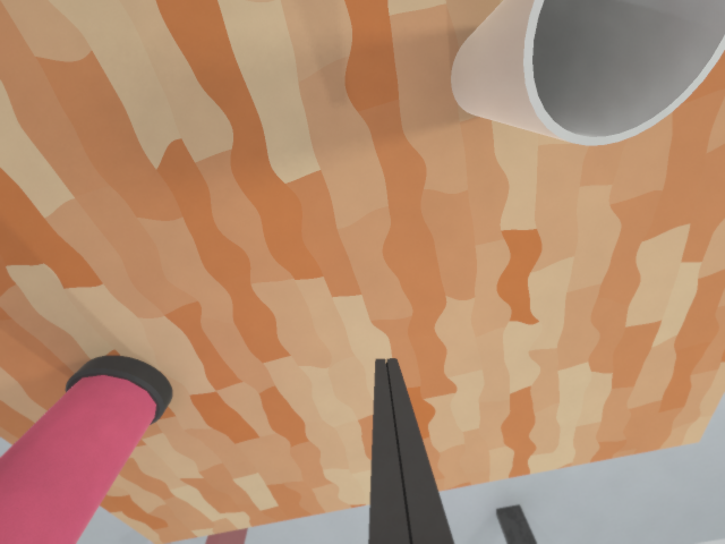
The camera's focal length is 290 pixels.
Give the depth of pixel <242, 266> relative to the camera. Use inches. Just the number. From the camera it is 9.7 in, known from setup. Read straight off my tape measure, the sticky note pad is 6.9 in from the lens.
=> 9.7
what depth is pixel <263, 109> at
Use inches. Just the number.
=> 7.6
